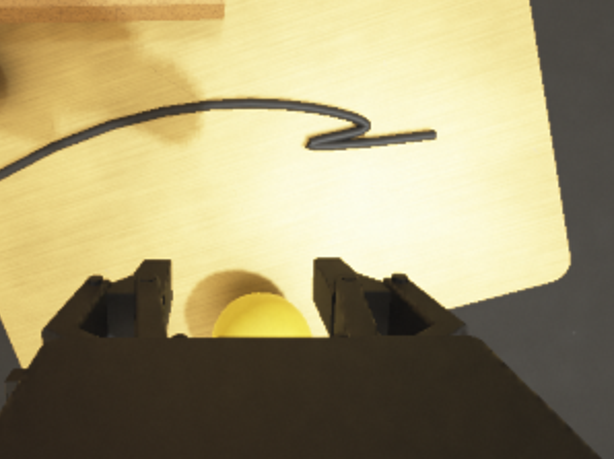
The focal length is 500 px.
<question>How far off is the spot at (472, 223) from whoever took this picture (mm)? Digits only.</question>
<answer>315</answer>
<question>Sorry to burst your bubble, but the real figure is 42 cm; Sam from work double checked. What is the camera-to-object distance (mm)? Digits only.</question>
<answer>420</answer>
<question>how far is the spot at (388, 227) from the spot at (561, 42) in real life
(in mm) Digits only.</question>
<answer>180</answer>
